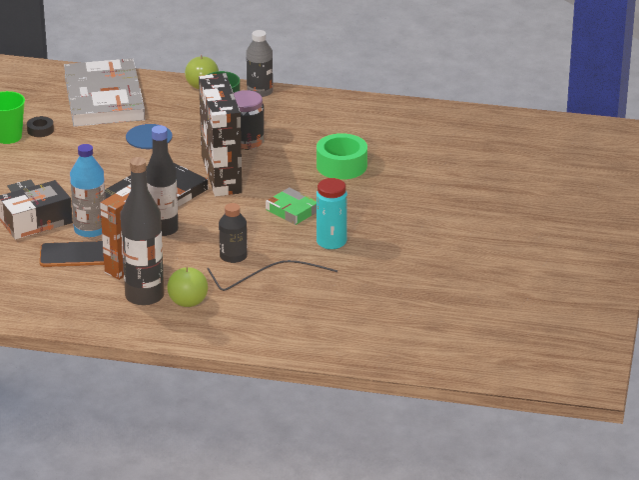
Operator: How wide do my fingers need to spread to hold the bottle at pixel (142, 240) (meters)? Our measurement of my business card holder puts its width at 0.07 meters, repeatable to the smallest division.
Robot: Roughly 0.08 meters.
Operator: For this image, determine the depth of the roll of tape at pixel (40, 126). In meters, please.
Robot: Roughly 4.88 meters.
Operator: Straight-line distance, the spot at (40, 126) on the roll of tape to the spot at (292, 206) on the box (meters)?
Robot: Roughly 0.66 meters.
